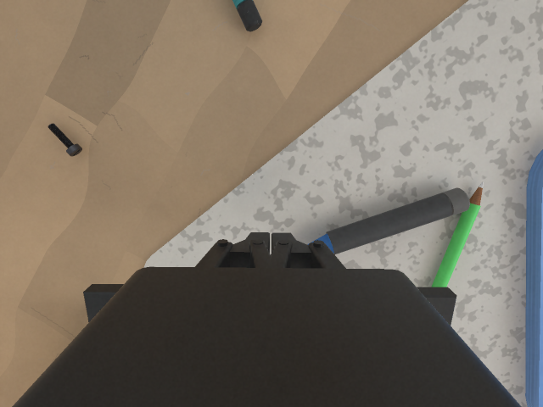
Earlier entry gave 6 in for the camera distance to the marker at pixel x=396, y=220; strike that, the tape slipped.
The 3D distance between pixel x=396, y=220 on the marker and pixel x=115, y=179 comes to 6 in.
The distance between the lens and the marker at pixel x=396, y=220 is 7 in.
